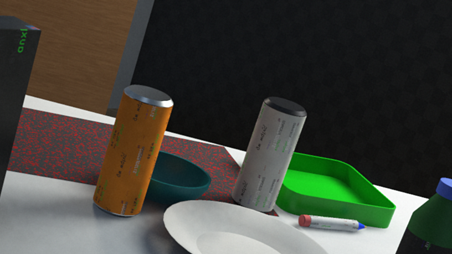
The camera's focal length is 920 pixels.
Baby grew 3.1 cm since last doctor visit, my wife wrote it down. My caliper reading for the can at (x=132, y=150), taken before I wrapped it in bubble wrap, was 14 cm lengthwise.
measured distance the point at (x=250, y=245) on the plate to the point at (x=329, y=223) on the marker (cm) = 16.3
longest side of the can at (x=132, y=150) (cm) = 14
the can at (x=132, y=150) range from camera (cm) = 94.7
